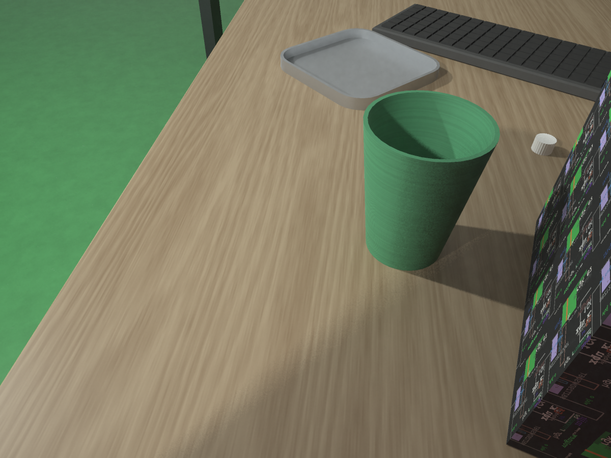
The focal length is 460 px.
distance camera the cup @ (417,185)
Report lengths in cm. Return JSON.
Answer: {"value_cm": 29.2}
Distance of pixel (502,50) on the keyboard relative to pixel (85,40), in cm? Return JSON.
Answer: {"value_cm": 253.6}
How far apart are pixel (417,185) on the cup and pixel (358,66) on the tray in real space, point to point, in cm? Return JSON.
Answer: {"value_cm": 36.8}
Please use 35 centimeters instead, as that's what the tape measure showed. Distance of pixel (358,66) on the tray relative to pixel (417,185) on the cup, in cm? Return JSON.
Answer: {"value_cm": 35}
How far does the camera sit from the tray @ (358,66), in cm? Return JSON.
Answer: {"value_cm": 57.9}
